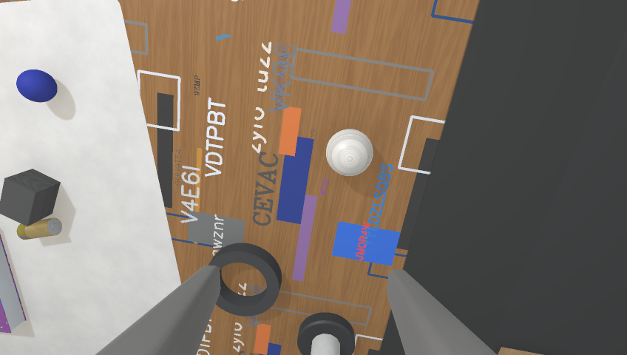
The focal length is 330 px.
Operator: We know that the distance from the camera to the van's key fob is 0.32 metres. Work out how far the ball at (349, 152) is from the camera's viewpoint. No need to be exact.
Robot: About 0.38 metres from the camera.
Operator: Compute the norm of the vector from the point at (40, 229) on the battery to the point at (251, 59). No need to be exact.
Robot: ~0.39 metres
